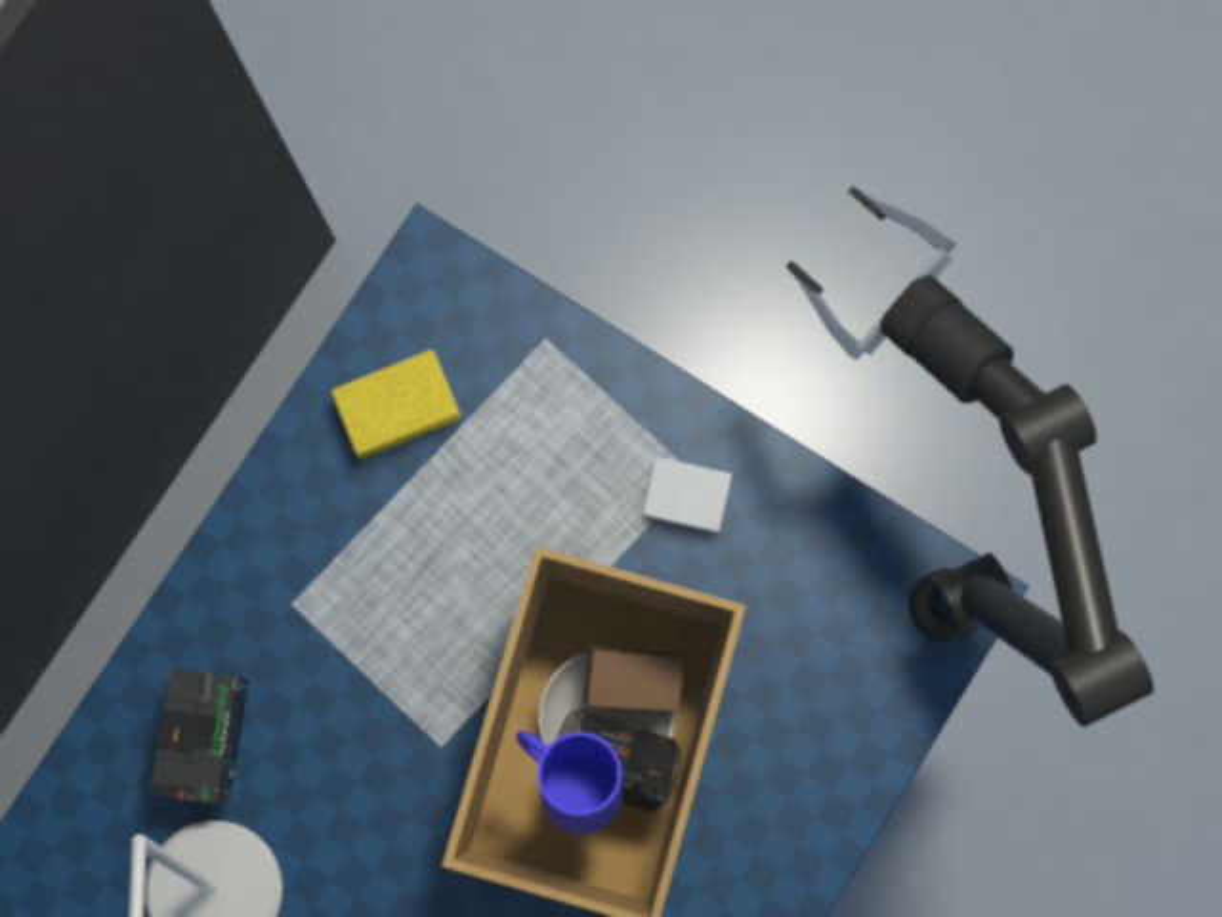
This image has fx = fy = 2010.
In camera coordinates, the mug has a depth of 6 feet.
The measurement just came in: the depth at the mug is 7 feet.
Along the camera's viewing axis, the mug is 7 feet out.
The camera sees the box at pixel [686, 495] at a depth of 8 feet.
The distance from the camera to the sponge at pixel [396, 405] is 8 feet.
